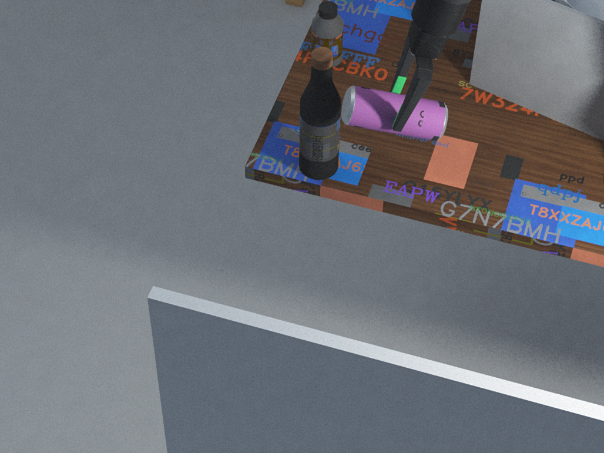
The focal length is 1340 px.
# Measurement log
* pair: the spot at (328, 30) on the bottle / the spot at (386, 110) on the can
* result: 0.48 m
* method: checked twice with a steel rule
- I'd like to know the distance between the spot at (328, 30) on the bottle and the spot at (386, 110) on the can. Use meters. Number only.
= 0.48
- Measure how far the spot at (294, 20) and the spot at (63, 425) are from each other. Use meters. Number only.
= 1.55
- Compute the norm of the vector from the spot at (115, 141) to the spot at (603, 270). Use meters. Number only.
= 1.4
